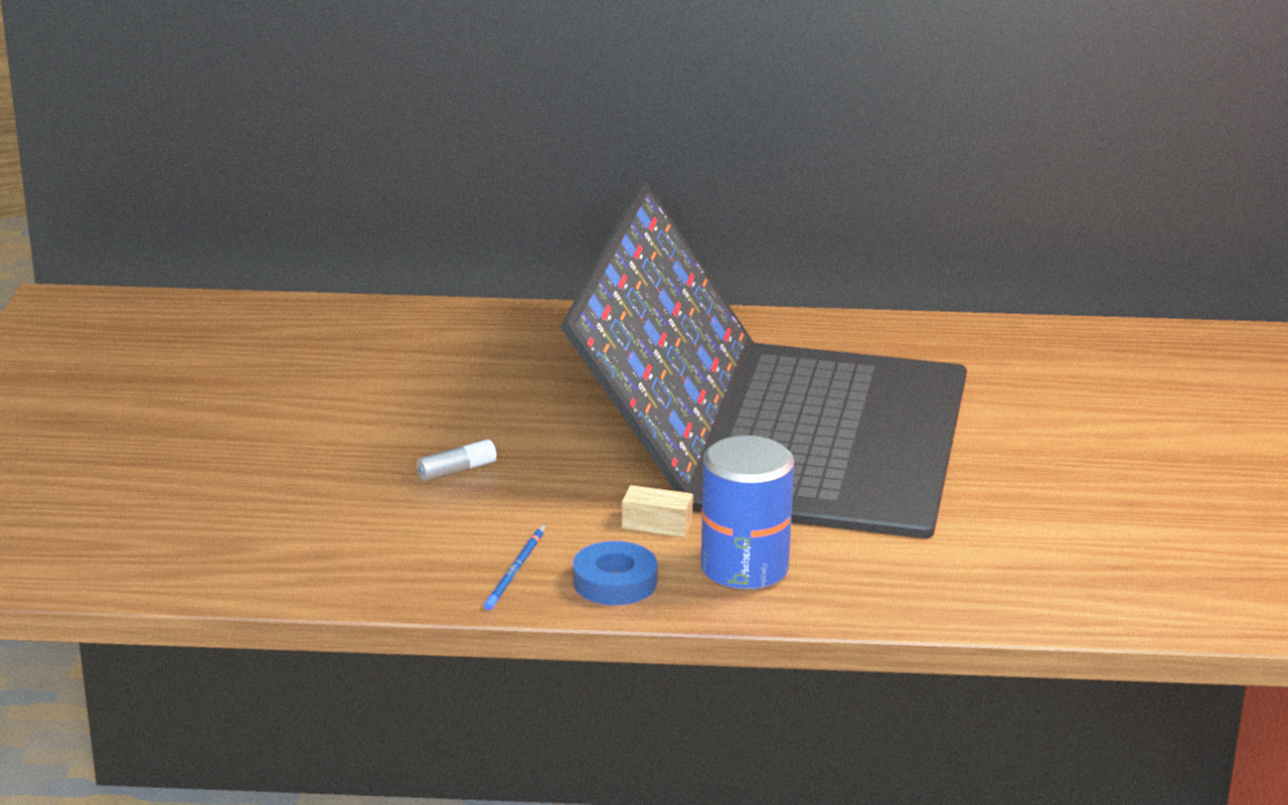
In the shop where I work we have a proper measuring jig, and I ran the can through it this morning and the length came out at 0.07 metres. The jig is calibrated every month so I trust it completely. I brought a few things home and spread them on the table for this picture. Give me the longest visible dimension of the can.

The answer is 0.07 metres.

